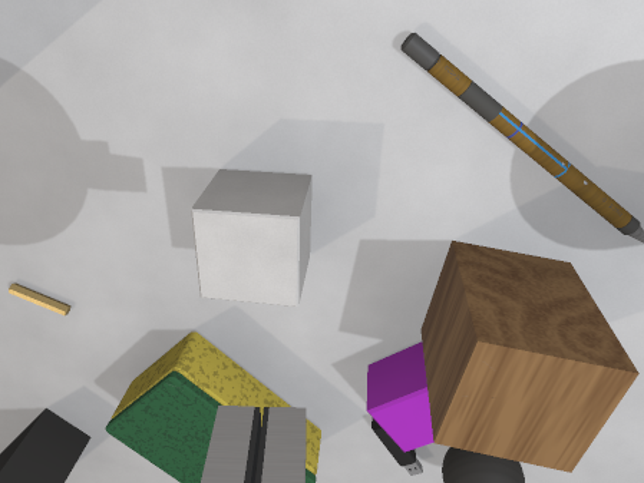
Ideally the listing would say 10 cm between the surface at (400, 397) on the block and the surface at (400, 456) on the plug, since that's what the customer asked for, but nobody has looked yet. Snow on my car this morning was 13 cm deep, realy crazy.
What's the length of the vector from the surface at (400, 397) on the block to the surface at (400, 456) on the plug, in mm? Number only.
76

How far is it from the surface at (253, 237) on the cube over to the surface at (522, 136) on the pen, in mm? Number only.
113

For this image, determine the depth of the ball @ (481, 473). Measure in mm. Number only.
266

